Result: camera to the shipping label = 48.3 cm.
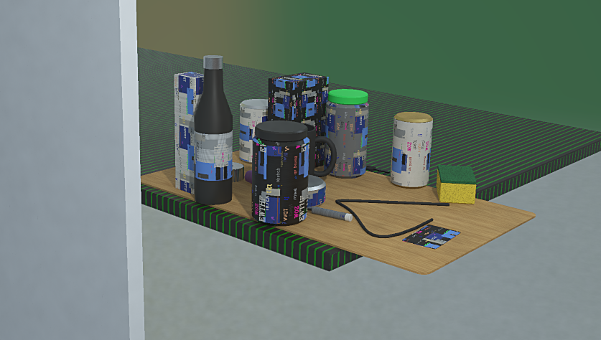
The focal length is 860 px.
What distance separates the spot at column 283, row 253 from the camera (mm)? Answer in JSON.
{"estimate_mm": 1243}
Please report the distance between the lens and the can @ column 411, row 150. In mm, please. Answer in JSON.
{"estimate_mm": 1448}
